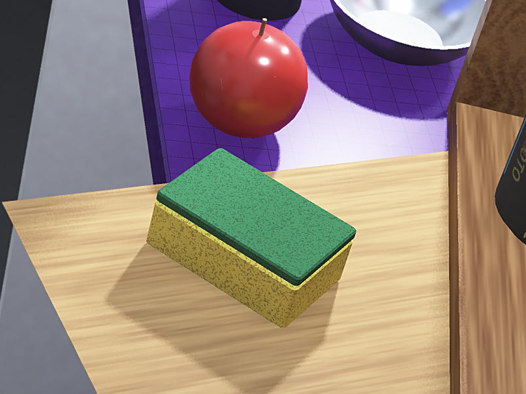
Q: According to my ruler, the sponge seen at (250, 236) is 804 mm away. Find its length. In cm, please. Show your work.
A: Distance ≈ 80.4 cm, as given
Edge pixels: (168, 183), (331, 286)
Apparent span = √((331 - 168)² + (286 - 183)²) = 193 px
Focal length ≈ 1710 px
Physical span = distance · apparent span / focal length = 80.4 · 193 / 1710 = 9.1 cm
